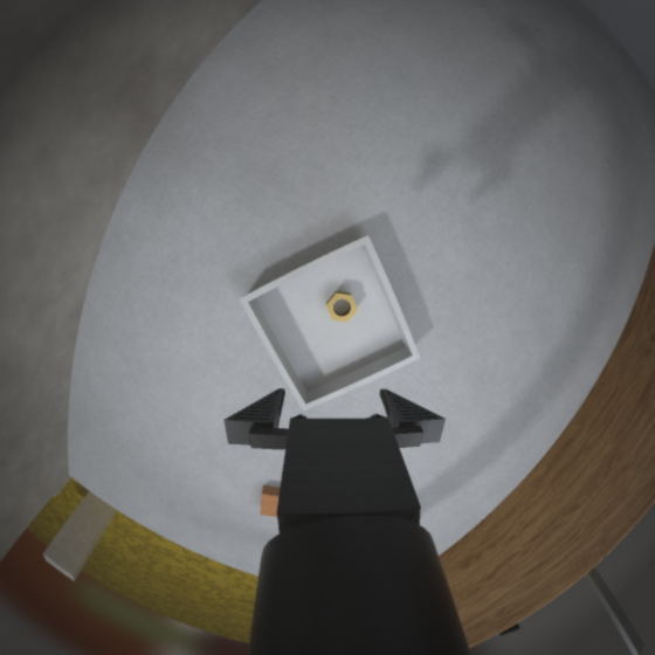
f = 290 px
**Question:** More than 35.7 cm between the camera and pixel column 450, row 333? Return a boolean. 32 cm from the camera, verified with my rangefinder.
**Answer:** false

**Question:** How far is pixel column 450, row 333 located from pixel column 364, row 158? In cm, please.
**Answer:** 21.7

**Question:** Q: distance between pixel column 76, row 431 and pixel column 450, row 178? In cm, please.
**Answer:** 66.7

